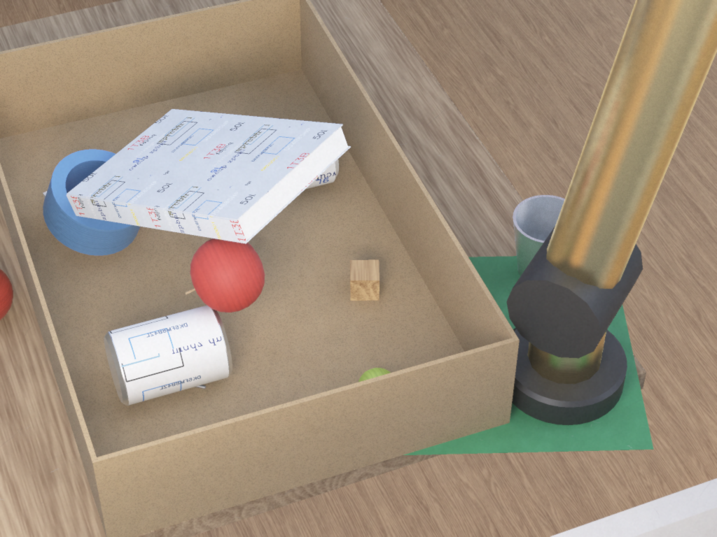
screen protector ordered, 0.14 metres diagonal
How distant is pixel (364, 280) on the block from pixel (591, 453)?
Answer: 1.16 metres
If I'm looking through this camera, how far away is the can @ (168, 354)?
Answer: 1.44 metres
